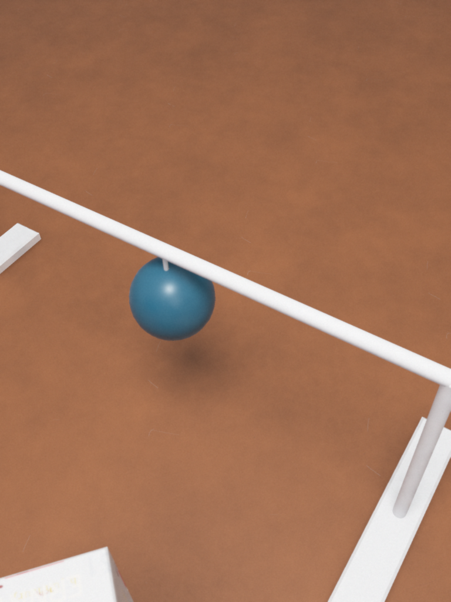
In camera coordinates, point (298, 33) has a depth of 91.9 centimeters.
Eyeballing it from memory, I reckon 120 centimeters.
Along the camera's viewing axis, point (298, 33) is 91.9 centimeters out.
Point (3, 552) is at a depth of 44.4 centimeters.
